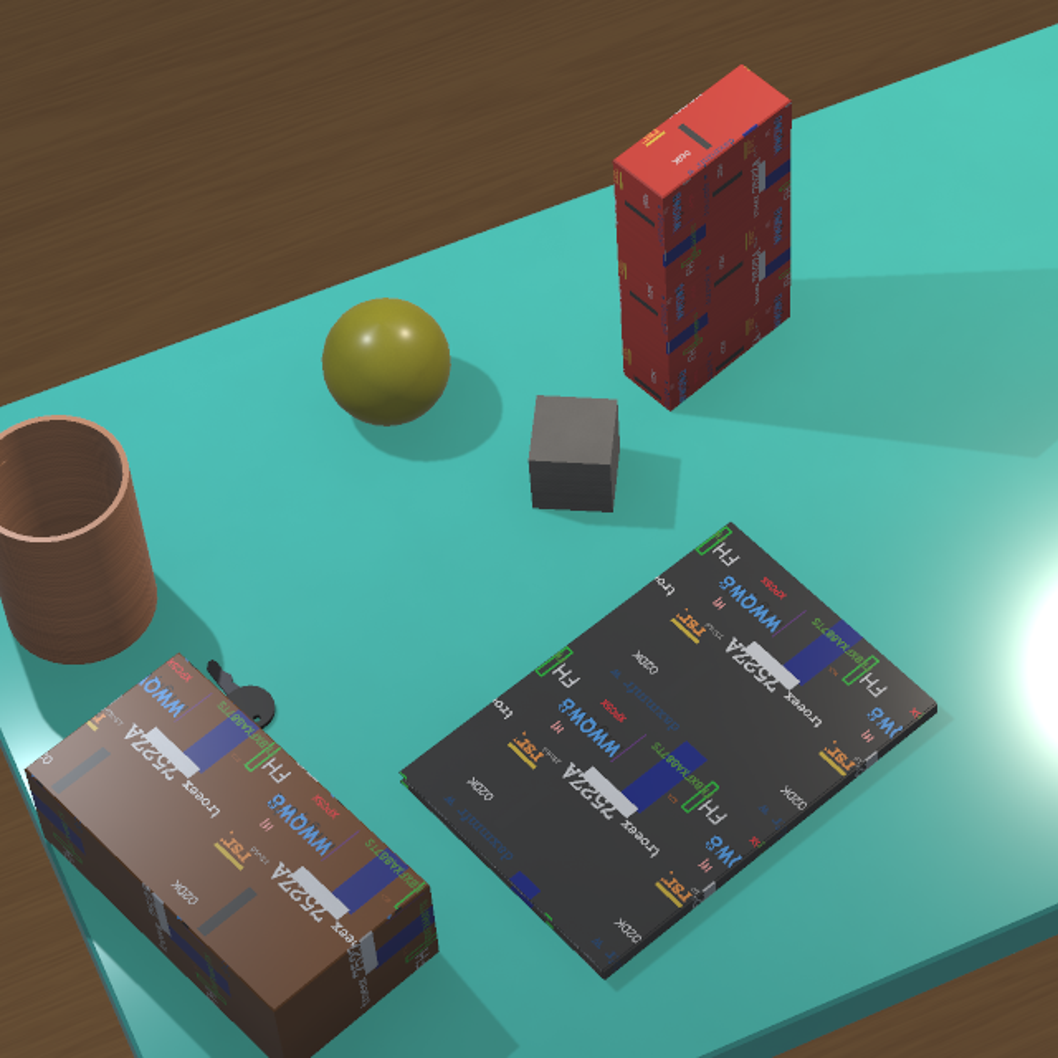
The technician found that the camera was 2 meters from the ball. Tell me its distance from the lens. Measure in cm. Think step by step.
Depth = 200.0 cm (as stated)
So the depth is 200.0 cm.
